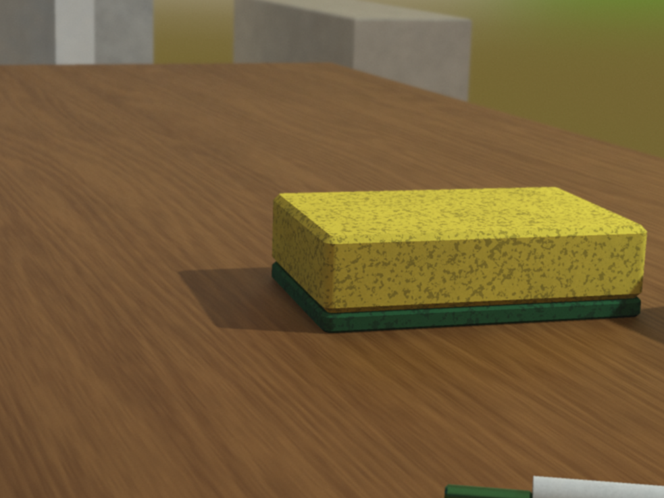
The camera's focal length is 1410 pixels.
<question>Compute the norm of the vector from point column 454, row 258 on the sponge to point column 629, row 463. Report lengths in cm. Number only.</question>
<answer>11.4</answer>
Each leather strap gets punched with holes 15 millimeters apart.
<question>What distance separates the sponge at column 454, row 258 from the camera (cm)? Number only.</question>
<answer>42.3</answer>
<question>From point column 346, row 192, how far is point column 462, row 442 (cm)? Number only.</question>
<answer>16</answer>
